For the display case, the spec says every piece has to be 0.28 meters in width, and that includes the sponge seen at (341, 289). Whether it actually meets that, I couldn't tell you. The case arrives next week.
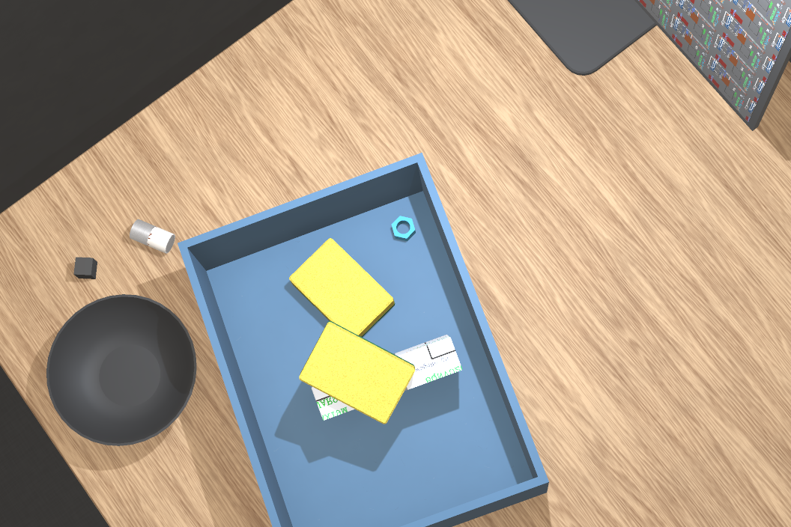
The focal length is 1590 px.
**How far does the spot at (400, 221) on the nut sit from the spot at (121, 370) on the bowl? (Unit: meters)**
approximately 0.38 meters

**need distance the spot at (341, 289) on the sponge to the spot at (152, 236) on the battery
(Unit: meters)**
approximately 0.24 meters

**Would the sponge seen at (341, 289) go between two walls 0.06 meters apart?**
no

